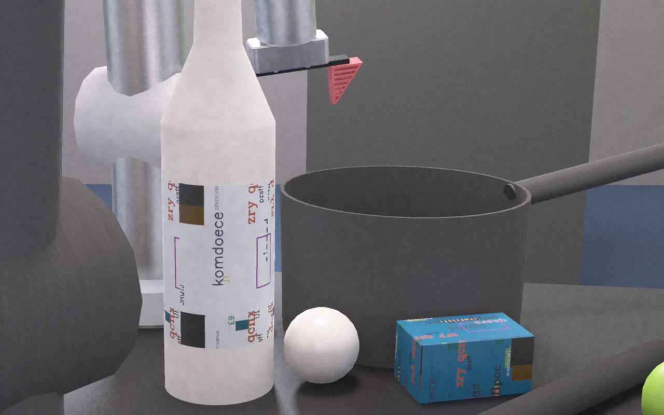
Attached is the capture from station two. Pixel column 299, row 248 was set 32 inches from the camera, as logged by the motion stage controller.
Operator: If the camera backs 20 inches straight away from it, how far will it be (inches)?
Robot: 52
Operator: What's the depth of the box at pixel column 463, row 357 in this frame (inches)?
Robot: 28.6
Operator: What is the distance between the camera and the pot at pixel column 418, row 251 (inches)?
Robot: 30.2
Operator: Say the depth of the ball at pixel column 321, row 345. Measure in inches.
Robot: 28.8
